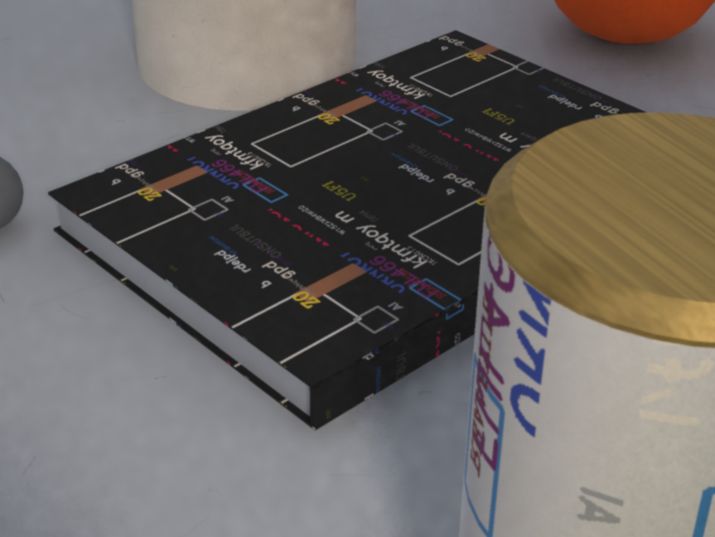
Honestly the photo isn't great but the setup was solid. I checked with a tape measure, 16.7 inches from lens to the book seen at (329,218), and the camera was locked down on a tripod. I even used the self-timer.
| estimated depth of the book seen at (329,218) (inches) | 16.7 |
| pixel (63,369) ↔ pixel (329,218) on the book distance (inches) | 4 |
